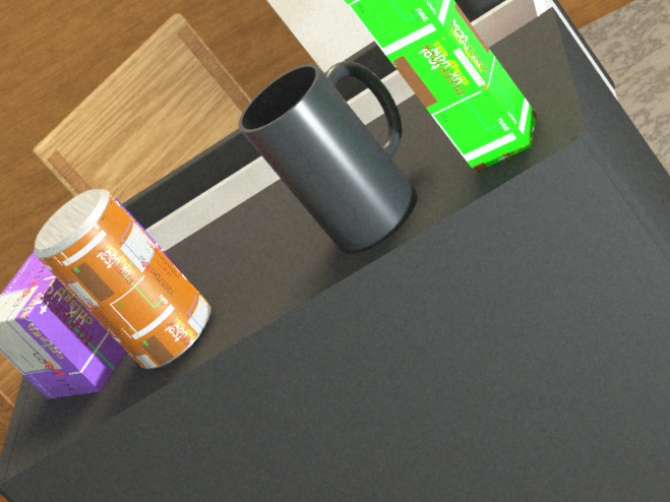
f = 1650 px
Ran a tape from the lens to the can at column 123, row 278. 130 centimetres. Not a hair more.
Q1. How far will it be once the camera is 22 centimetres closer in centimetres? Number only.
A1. 108

